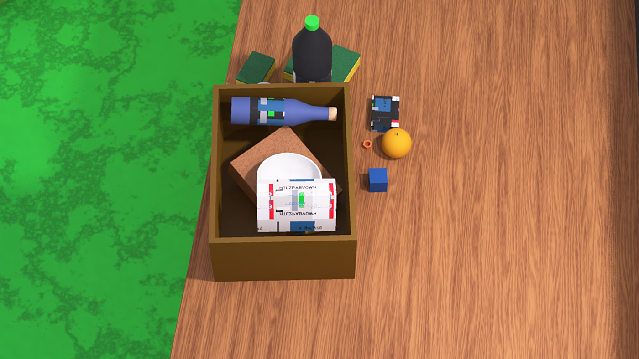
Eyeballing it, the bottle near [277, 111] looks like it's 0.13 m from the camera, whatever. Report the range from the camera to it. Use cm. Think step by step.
Real size ≈ 5.8 cm
Endpoints: (283, 125), (284, 99)
Size in pixels = √((284 - 283)² + (125 - 99)²) = 26 px
Focal length ≈ 1150 px
Depth = focal length × real size / size in pixels = 1150 × 5.8 / 26 = 256.5 cm
